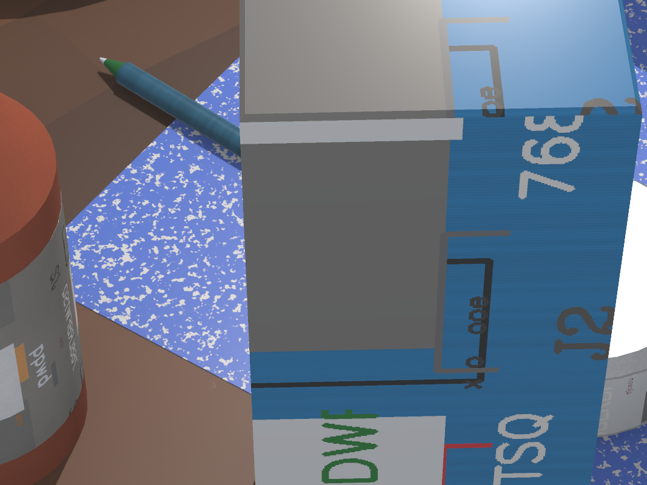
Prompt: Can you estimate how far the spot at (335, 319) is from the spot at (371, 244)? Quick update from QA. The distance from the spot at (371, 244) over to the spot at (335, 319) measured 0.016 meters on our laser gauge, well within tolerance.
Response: 0.016 meters

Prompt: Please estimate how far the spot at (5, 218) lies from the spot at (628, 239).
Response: 0.179 meters

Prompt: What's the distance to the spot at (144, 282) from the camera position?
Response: 0.643 meters

